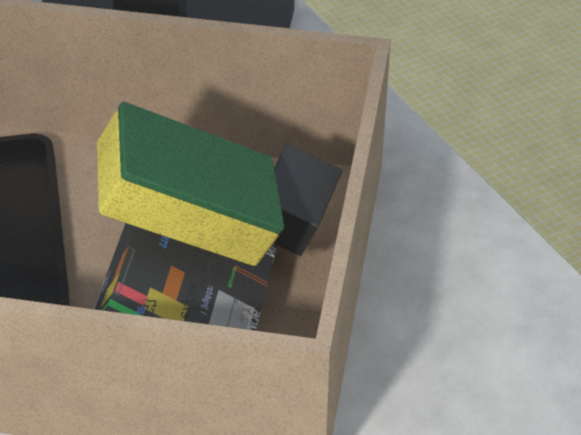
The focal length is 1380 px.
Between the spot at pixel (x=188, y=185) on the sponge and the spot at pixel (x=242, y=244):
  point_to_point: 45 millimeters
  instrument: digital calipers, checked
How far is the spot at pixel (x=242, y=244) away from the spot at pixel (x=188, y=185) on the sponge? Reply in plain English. Using the given value, 45 millimeters.
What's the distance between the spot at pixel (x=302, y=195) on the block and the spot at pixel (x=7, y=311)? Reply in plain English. It comes to 184 millimeters.
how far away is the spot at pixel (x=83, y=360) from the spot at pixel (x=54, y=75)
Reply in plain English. It comes to 256 millimeters.
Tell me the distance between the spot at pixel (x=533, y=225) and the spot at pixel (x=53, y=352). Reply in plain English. Straight line: 1365 millimeters.
